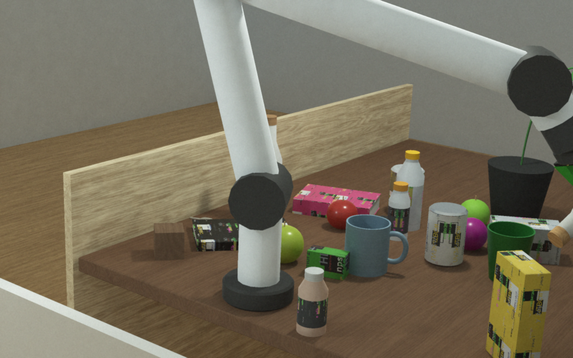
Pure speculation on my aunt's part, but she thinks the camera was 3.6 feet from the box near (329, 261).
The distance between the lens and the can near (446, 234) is 5.6 feet.
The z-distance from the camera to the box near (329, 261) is 5.4 feet.
